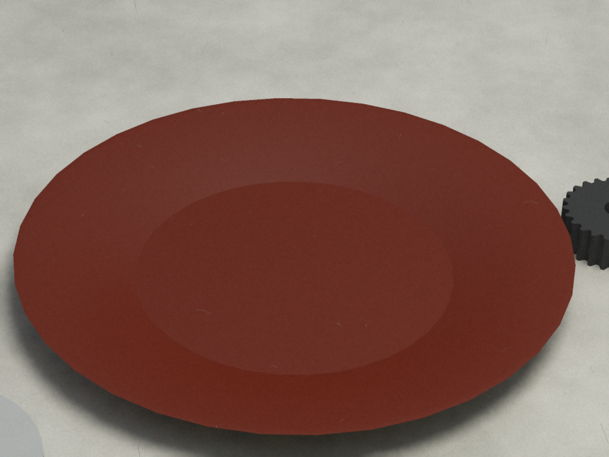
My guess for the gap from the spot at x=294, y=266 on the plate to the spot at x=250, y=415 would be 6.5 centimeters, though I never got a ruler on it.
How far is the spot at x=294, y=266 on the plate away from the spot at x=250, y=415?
About 11.1 centimeters.

